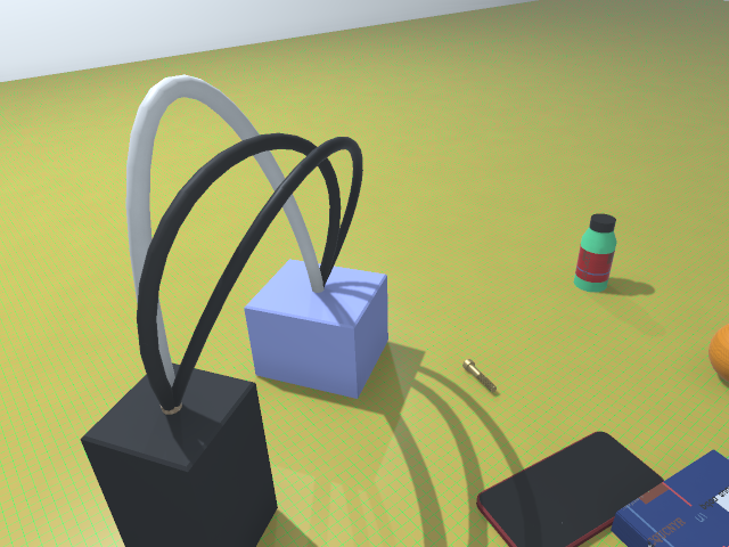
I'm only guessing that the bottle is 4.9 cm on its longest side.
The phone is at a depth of 47.5 cm.
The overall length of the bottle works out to 10.3 cm.
